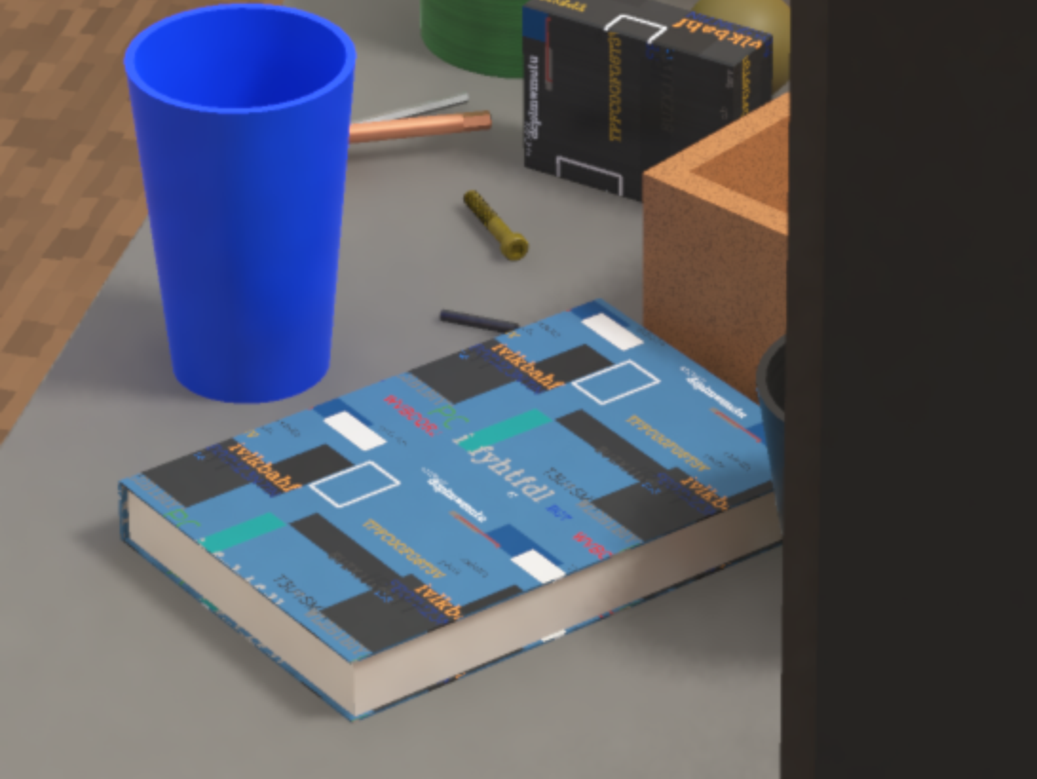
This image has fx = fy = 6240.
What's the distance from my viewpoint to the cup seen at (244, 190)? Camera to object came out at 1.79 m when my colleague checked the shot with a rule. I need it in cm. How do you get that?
Depth ≈ 179.0 cm (as stated)
Answer: 179.0 cm
